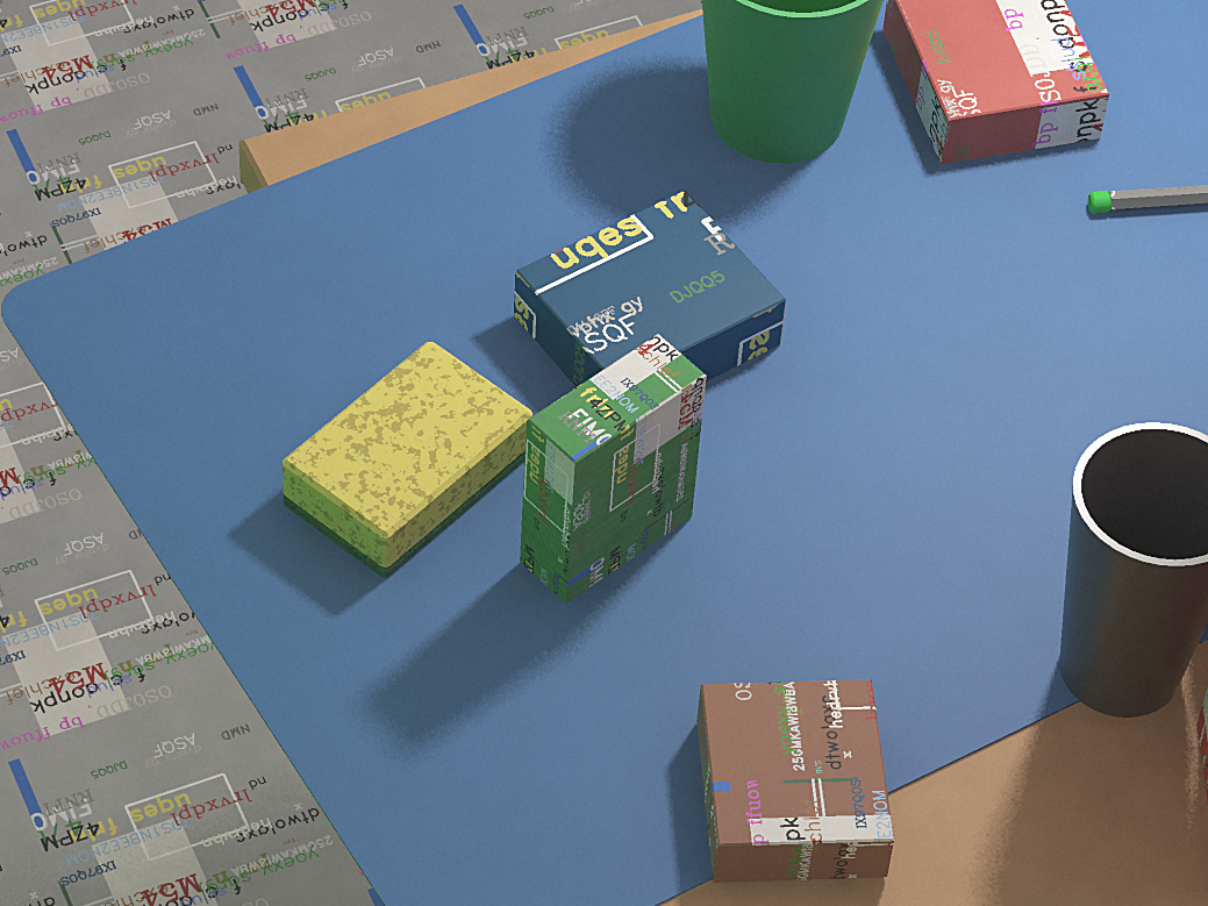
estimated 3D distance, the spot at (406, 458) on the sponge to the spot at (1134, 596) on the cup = 0.31 meters
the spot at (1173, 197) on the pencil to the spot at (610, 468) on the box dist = 0.34 meters
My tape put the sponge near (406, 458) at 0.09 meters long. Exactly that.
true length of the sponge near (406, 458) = 0.09 meters
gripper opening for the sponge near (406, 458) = 0.06 meters
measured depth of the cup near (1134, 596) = 1.39 meters
